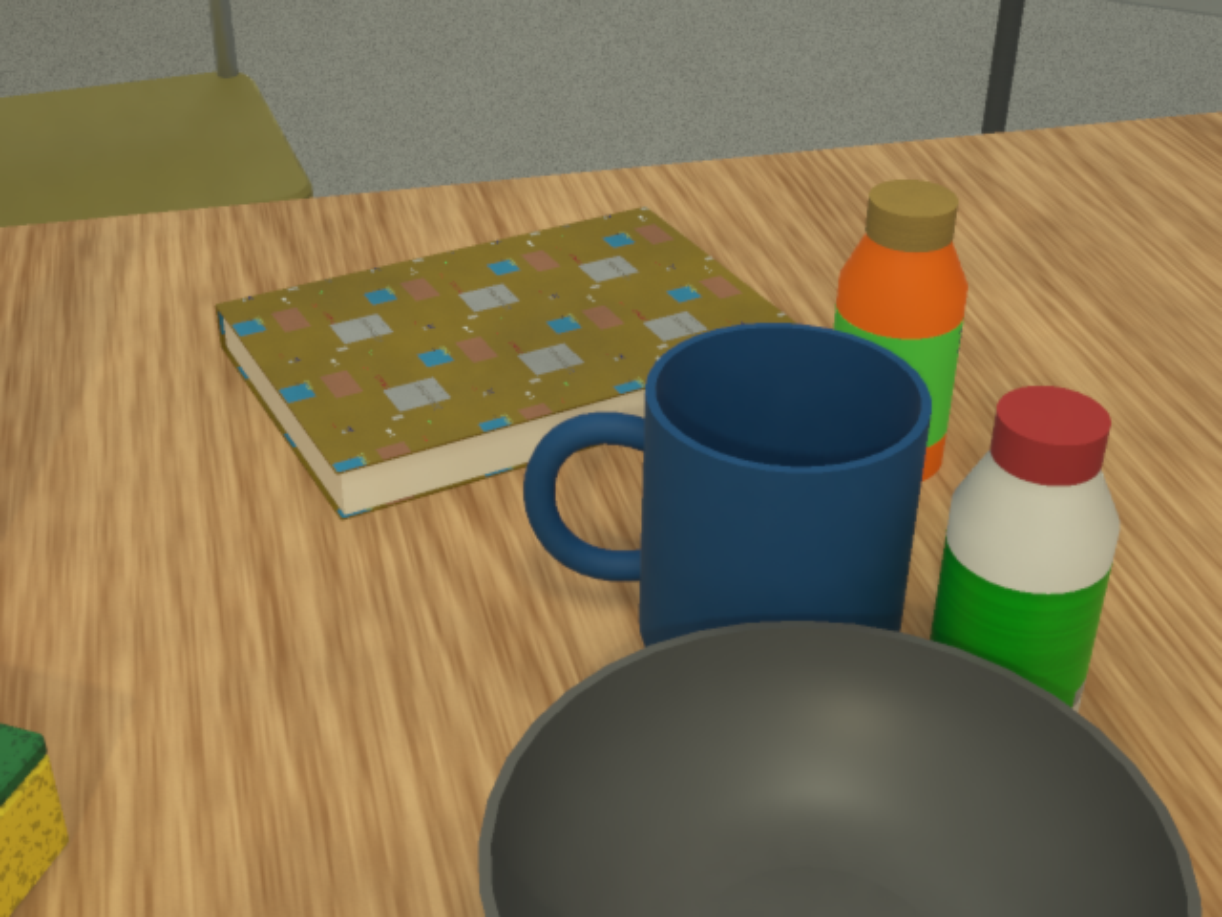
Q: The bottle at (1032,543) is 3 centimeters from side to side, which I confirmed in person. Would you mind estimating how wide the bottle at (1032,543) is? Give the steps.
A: True size = 3.0 cm (from the question)
No estimate is needed, so the answer is 3.0 cm.
